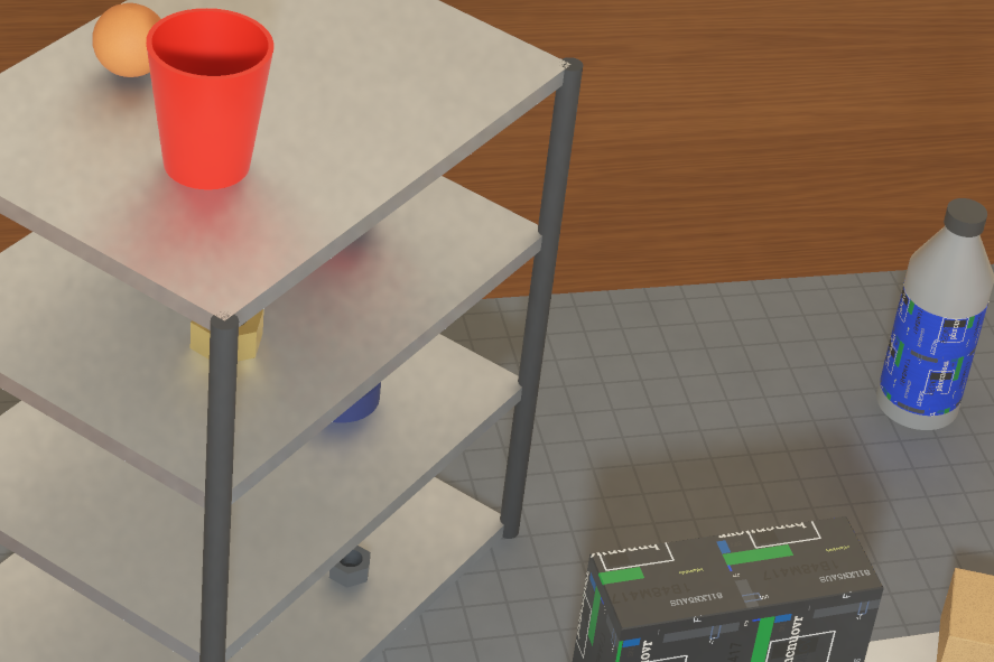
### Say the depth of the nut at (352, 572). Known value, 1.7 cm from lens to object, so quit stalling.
Roughly 1.7 m. The 1.7 cm figure must have the wrong number or unit.

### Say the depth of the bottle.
Around 1.87 m

